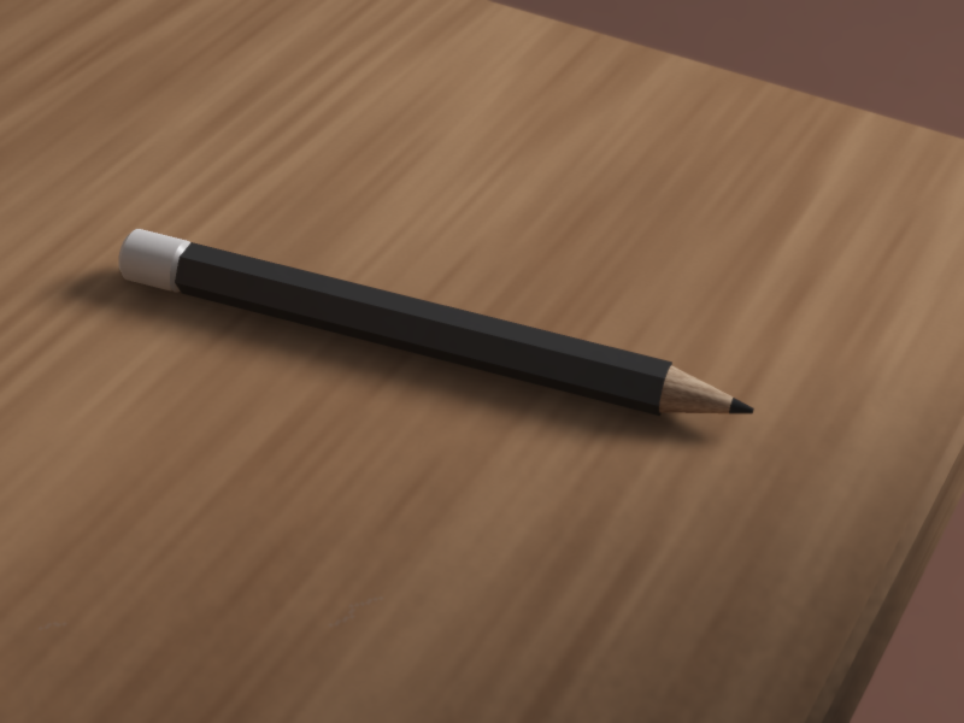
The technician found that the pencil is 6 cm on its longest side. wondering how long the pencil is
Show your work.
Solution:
Actual span = 6.0 cm (given)
No estimate is needed, so the answer is 6.0 cm.
